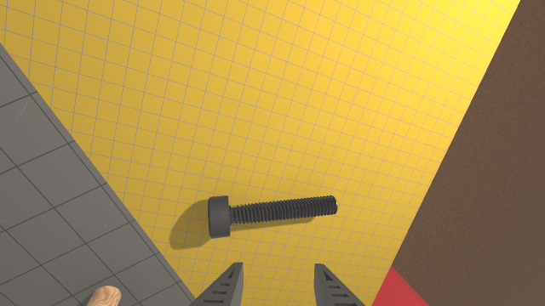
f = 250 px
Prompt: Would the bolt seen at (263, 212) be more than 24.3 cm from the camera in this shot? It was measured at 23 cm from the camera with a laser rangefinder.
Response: nope

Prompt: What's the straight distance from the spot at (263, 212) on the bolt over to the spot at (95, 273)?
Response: 17.3 cm

